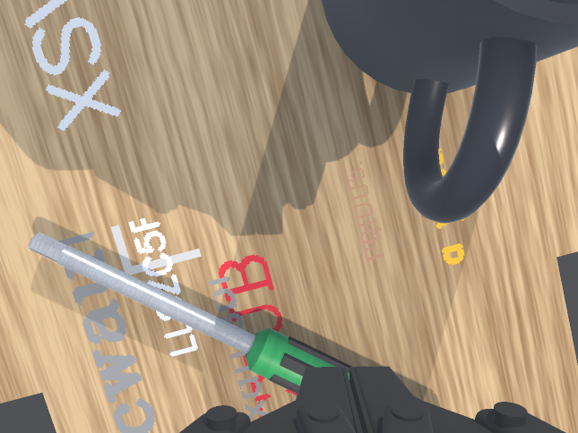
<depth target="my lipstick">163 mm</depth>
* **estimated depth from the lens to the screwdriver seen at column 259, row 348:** 152 mm
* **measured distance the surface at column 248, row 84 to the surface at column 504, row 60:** 88 mm
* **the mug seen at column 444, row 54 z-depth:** 107 mm
